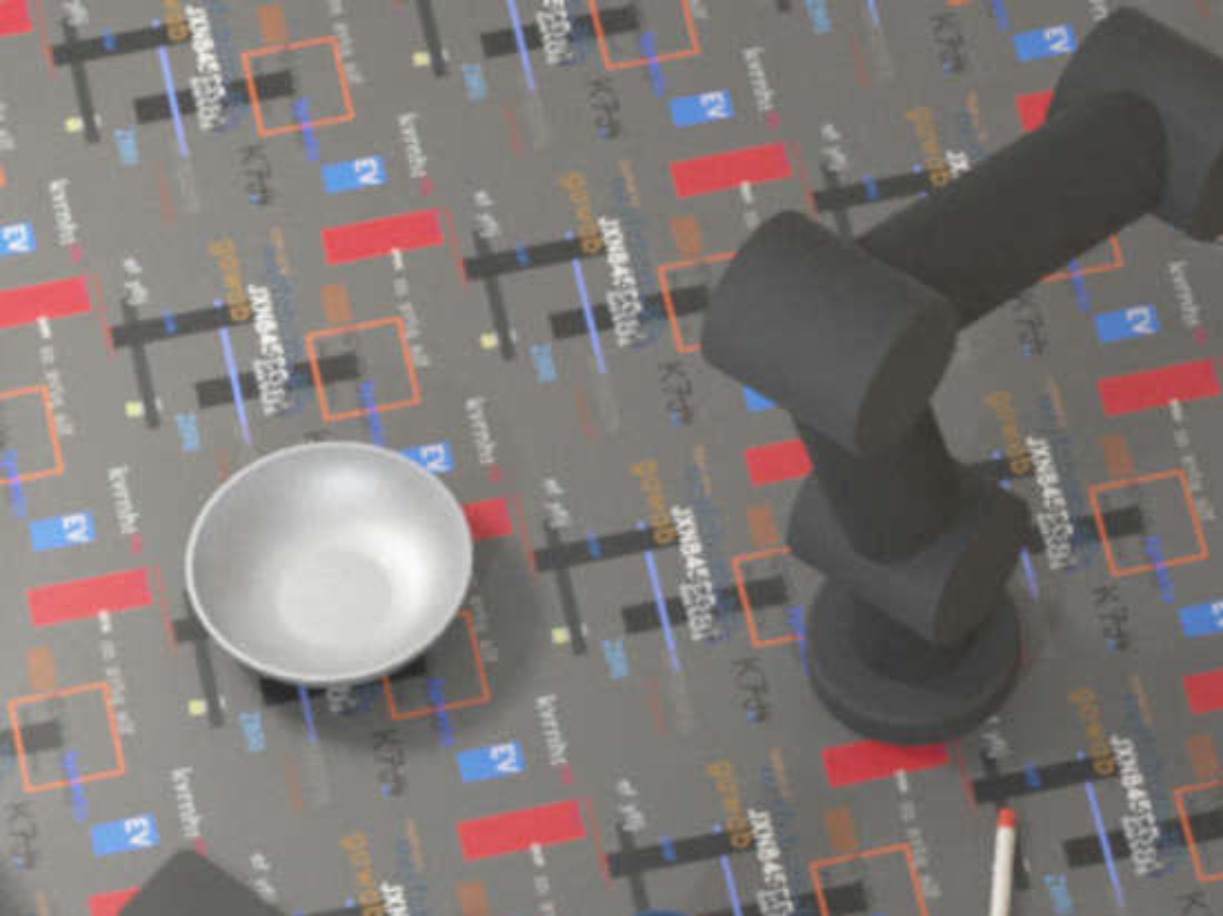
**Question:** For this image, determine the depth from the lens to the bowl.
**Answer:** 5.41 m

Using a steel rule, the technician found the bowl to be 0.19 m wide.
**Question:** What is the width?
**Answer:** 0.19 m

